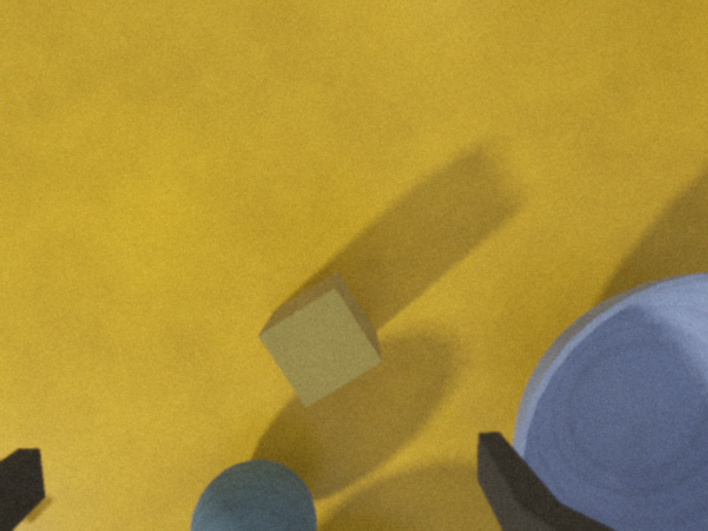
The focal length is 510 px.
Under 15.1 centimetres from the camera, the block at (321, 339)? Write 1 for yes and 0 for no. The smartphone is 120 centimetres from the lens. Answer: 0
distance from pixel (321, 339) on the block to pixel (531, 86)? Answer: around 14.9 centimetres
